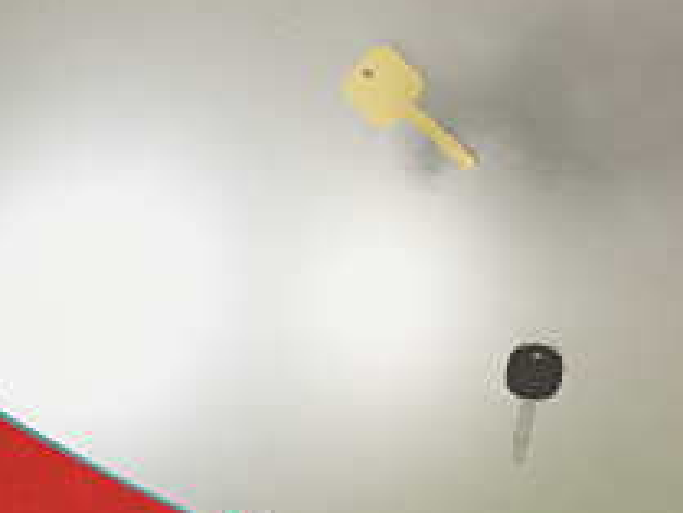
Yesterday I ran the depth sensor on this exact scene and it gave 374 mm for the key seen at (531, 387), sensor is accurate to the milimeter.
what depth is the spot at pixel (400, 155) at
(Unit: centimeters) 35.9 centimetres
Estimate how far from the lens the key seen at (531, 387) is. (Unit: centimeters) 37.4 centimetres
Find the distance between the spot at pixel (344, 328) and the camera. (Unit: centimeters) 38.8 centimetres
